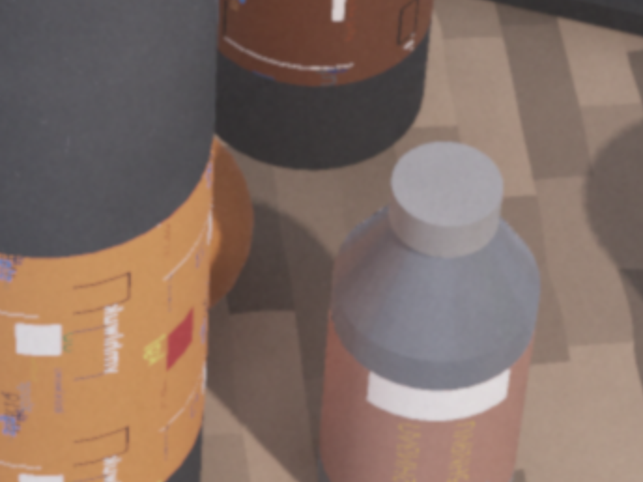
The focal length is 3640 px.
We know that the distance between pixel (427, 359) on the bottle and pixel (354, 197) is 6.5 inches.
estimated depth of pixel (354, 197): 45 inches
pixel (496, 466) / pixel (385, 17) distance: 5.9 inches
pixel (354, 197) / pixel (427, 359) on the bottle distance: 6.5 inches
